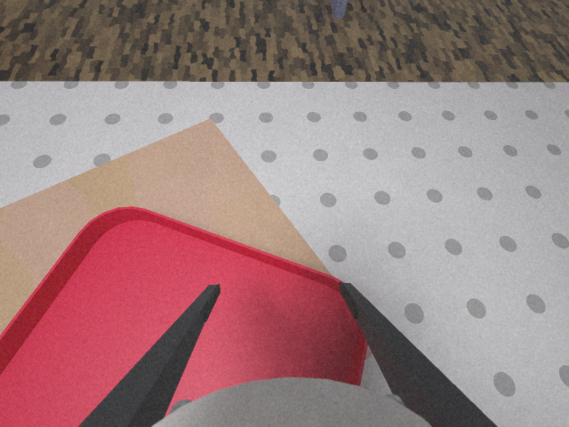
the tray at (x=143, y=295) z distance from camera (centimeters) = 22.2
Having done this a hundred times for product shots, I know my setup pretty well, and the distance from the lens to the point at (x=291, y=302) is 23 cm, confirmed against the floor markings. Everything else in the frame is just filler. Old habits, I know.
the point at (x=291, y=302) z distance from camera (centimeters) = 23
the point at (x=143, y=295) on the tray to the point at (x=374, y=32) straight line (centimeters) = 219.4
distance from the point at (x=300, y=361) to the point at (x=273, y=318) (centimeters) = 3.7
